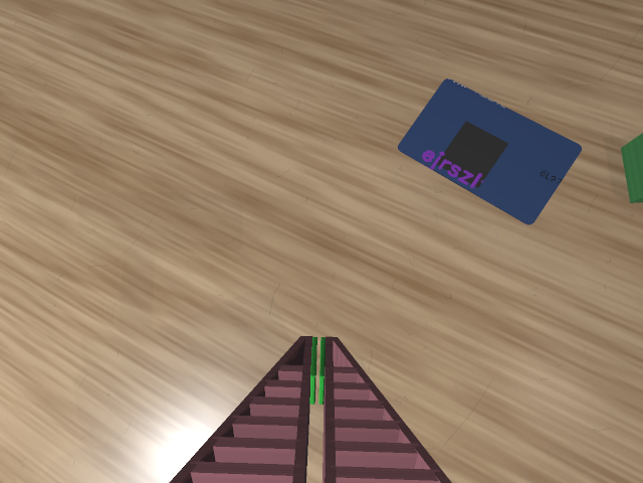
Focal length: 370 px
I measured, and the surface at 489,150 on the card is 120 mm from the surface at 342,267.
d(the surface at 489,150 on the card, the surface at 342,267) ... 120 mm
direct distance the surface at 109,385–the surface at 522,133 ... 315 mm
